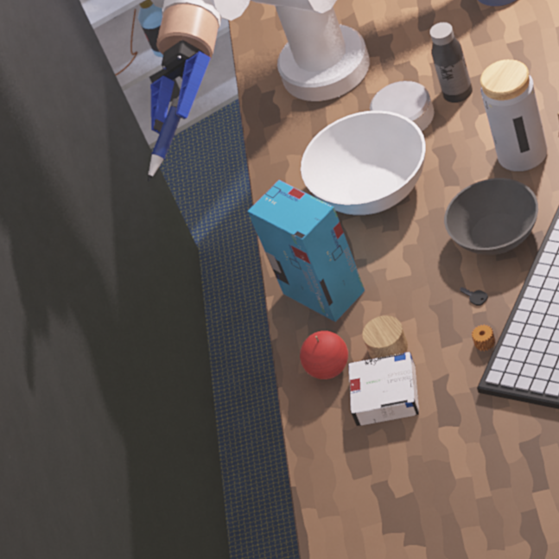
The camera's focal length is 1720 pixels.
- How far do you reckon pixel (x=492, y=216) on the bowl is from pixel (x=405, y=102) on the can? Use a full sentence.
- Going straight from pixel (x=492, y=216) on the bowl to pixel (x=405, y=102) on the can covers 24cm.
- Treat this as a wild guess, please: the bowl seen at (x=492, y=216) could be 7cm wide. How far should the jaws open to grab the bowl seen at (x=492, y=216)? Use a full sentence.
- The bowl seen at (x=492, y=216) measures 12cm across.
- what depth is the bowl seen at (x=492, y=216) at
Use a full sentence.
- The bowl seen at (x=492, y=216) is at a depth of 224cm.
